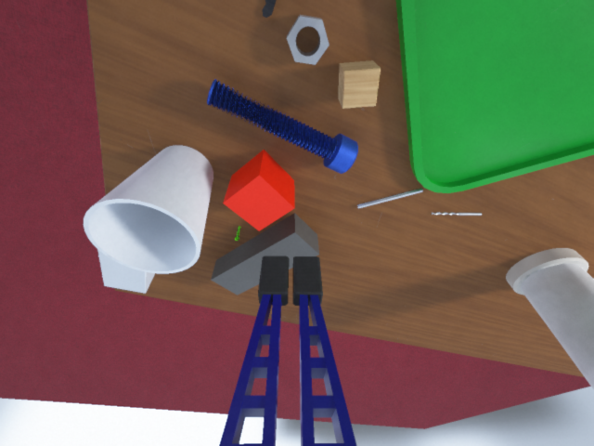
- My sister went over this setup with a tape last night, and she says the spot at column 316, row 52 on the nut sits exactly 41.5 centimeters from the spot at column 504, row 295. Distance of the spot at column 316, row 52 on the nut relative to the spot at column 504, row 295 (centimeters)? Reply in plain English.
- Straight-line distance, the spot at column 316, row 52 on the nut to the spot at column 504, row 295: 41.5 centimeters.
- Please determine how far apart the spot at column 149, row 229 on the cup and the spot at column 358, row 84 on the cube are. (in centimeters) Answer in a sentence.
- The segment joining the spot at column 149, row 229 on the cup and the spot at column 358, row 84 on the cube has a length of 18.1 centimeters.
